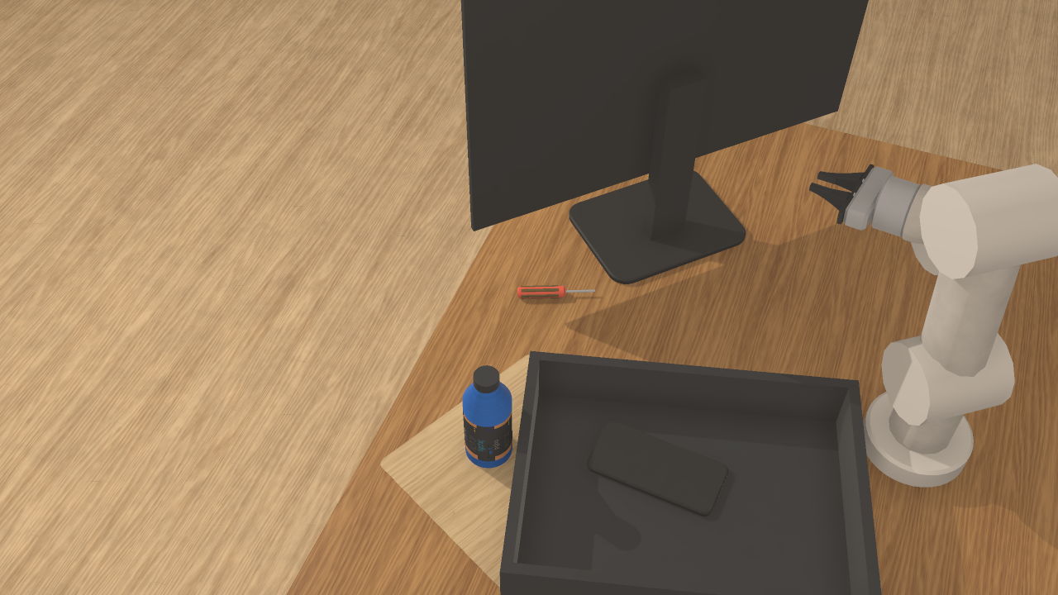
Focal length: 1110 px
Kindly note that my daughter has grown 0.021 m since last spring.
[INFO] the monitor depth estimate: 1.43 m
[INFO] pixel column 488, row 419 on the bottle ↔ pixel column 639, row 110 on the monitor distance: 0.45 m
